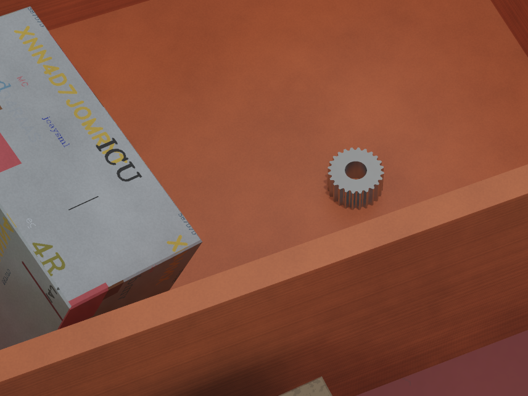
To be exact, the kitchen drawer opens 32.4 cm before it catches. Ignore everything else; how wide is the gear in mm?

26 mm.

